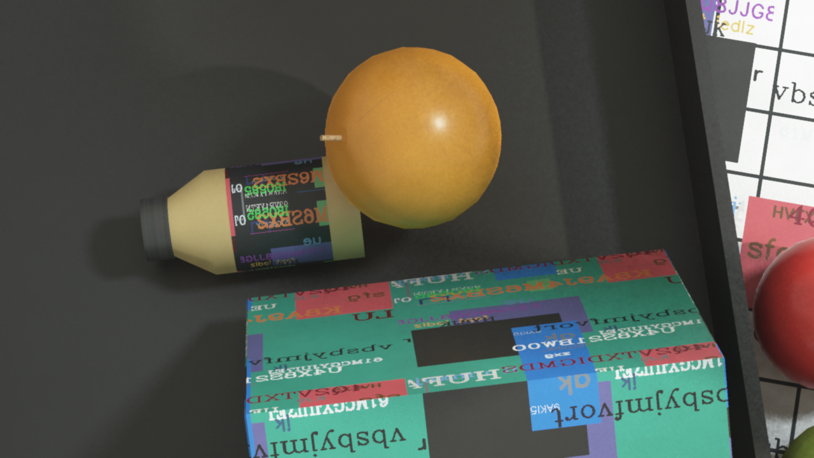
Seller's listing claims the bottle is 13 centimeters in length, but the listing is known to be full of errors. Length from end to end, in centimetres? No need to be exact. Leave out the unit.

10

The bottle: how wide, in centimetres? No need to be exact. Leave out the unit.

5

